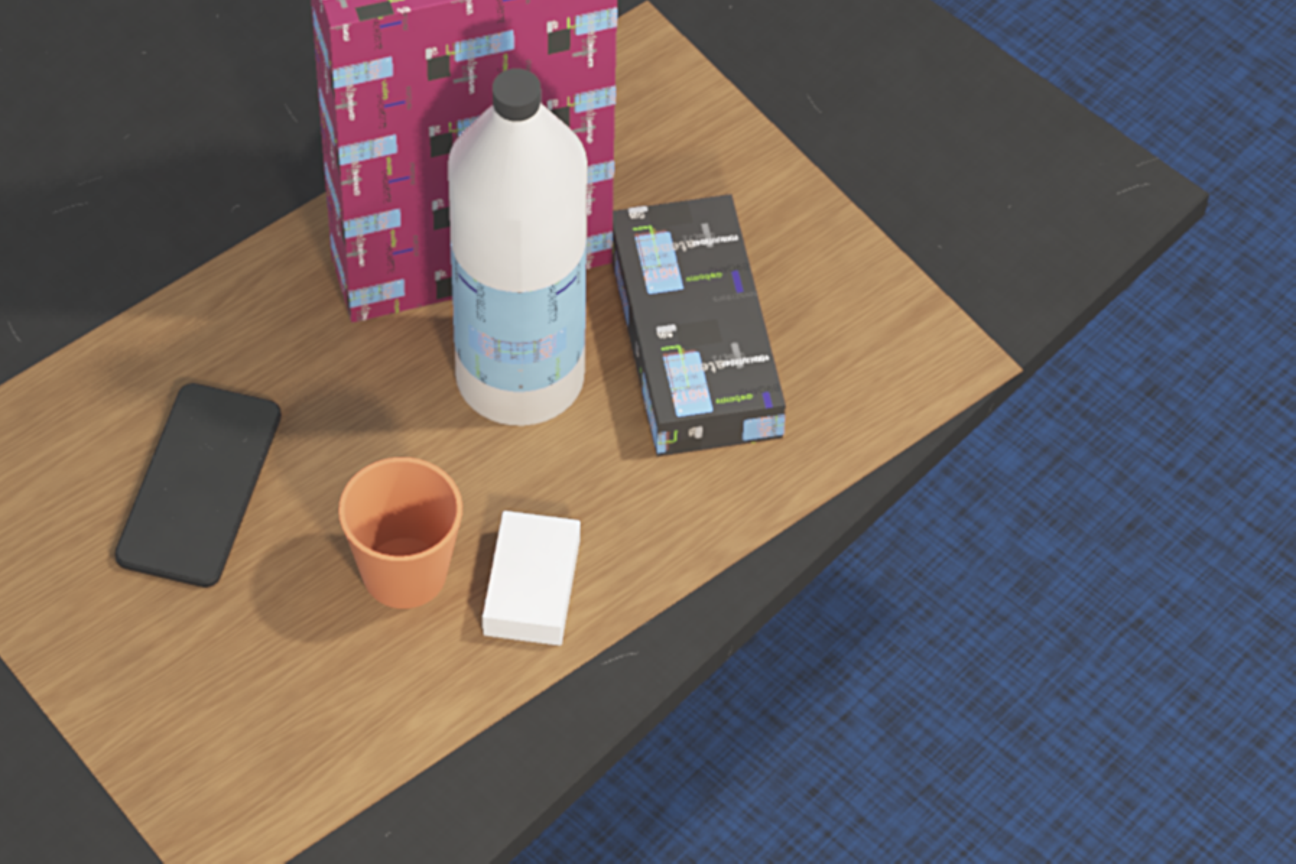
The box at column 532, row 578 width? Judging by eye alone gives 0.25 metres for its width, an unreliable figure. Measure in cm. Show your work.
Distance ≈ 255.3 cm
Opposite edges: (493, 571), (569, 584)
Span in pixels = √((569 − 493)² + (584 − 571)²) = 77 px
Focal length ≈ 3910 px
Real span = distance × span in pixels ÷ focal length = 255.3 × 77 ÷ 3910 = 5.0 cm
